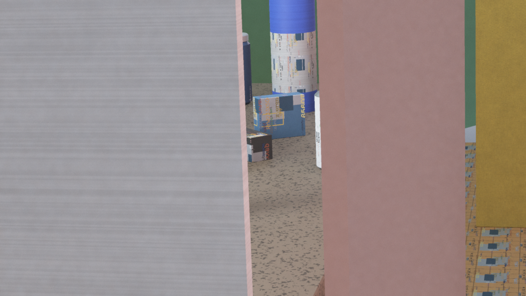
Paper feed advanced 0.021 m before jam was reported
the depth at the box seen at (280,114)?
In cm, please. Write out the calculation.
Actual span ≈ 9.2 cm
Edge pixels: (253, 116), (304, 114)
Apparent span = sqrt((304 - 253)^2 + (116 - 114)^2) = 51 px
Focal length ≈ 1310 px
Distance from the camera = focal length * actual span / apparent span = 1310 * 9.2 / 51 = 236.3 cm
